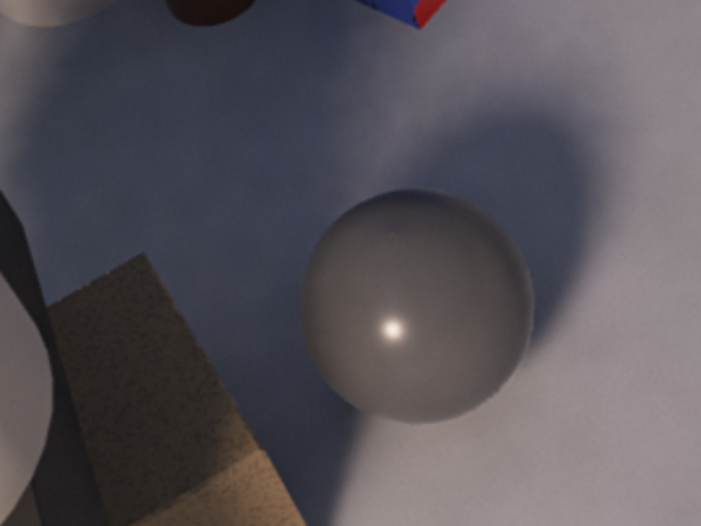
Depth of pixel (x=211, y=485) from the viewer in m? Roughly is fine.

0.44

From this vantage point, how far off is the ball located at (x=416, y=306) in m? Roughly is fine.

0.46

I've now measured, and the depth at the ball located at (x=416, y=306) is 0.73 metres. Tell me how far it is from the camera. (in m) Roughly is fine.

0.73

